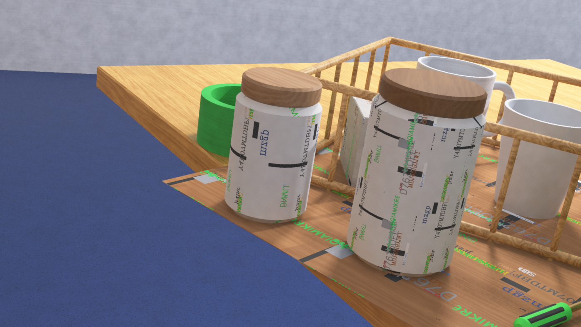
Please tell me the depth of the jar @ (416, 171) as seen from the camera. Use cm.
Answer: Close to 48.3cm.
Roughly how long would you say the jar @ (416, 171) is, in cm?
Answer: around 14.8cm
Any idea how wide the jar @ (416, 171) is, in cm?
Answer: roughly 7.7cm
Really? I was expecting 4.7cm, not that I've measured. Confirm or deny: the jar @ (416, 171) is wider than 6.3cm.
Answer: Yes.
